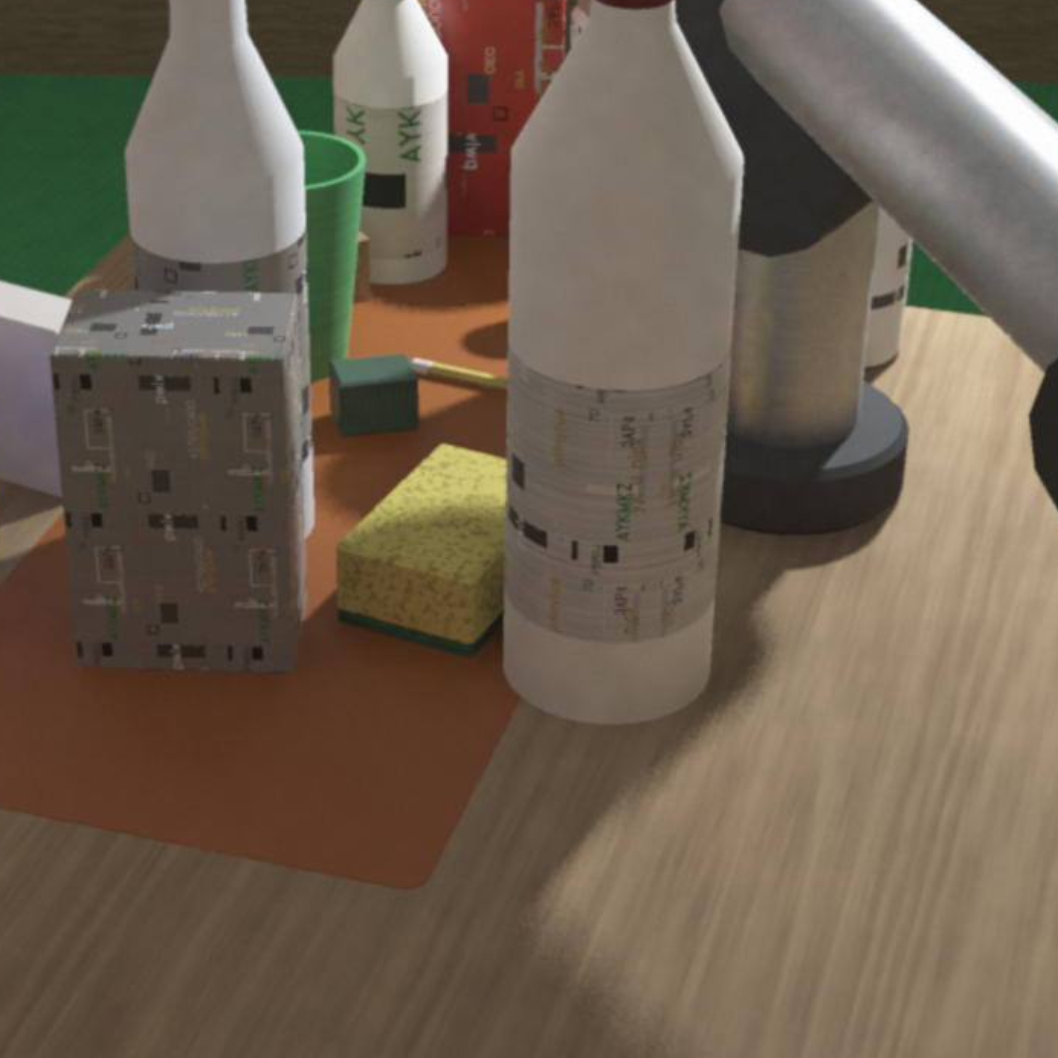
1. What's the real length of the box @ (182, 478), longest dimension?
0.16 m.
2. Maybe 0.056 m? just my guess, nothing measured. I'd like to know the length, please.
0.16 m.
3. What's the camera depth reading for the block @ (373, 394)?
1.23 m.
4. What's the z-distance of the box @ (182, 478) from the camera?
1.014 m.
